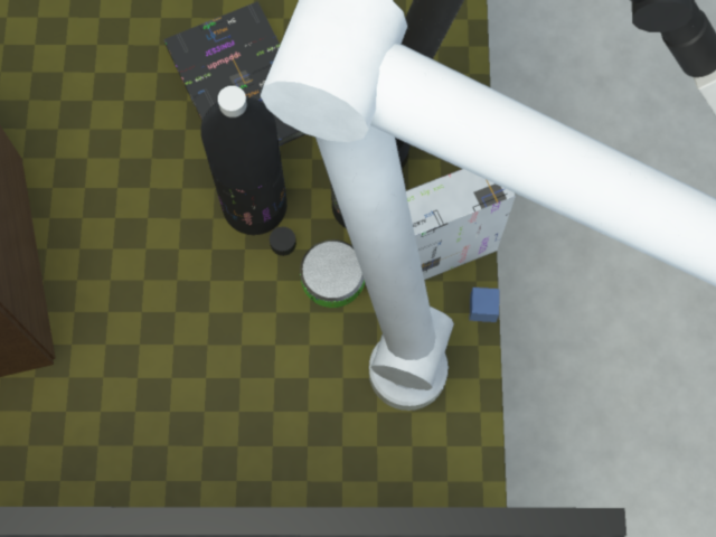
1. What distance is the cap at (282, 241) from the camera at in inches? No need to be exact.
Looks like 60 inches.
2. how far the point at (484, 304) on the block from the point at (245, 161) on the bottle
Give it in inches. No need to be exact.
That's roughly 15 inches.
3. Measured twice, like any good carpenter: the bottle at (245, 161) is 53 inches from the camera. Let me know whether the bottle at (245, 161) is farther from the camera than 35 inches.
Yes.
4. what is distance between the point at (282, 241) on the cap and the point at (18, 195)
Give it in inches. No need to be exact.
It comes to 14 inches.
